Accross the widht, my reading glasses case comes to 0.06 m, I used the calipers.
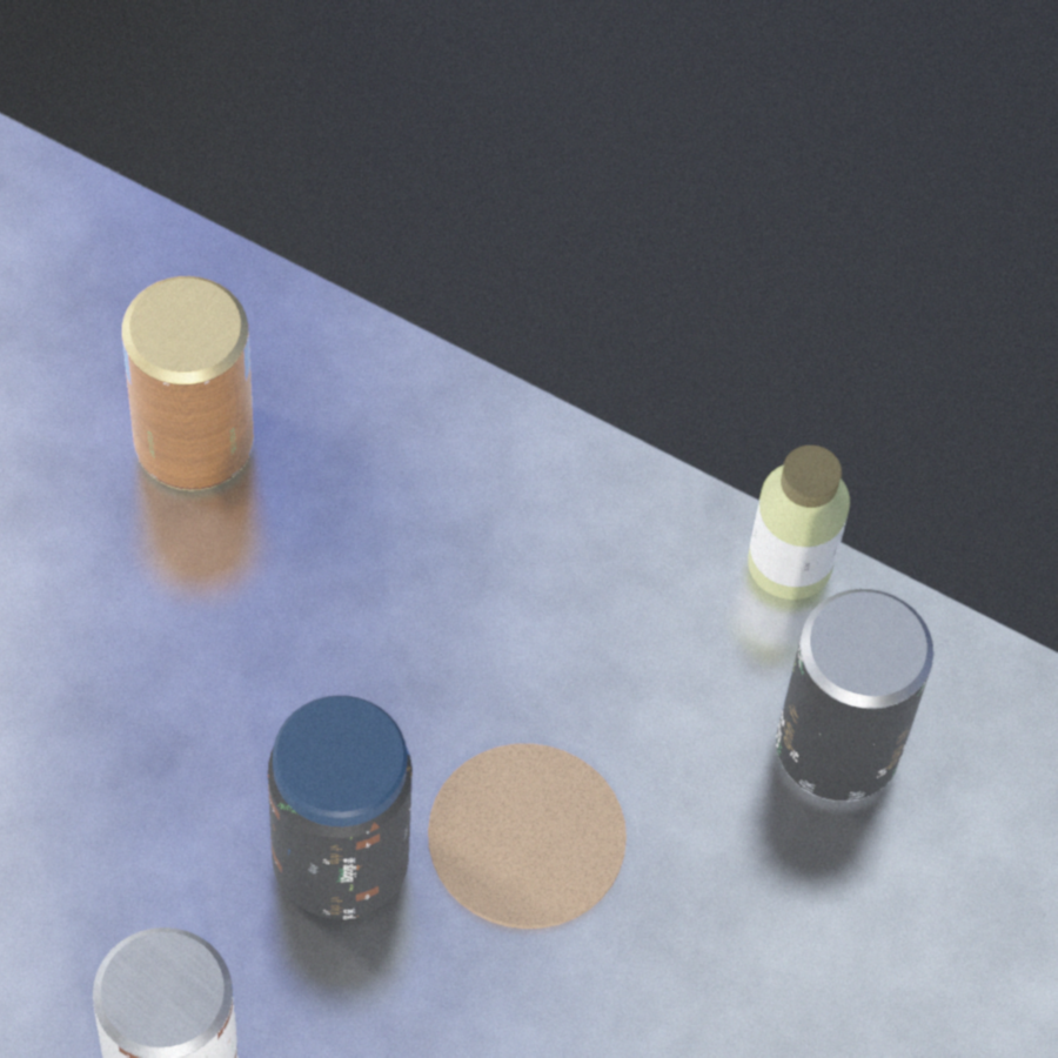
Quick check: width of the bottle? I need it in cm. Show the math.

Distance from the camera: about 181.8 cm
Edges: (758, 512), (841, 531)
Size in pixels = sqrt((841 - 758)^2 + (531 - 512)^2) = 85 px
Focal length: about 3480 px
Actual size = distance from the camera * size in pixels / focal length = 181.8 * 85 / 3480 = 4.4 cm
